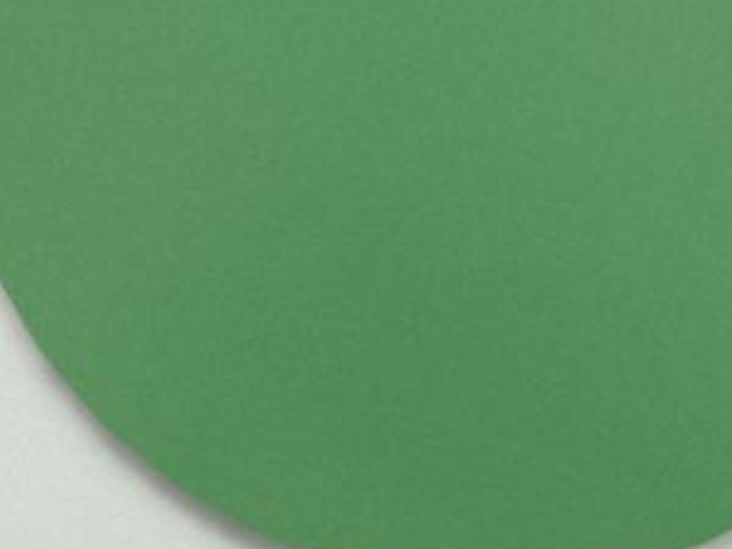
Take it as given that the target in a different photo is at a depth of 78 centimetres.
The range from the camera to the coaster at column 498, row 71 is 10.4 centimetres.
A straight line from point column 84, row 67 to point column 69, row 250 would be 1.5 centimetres long.
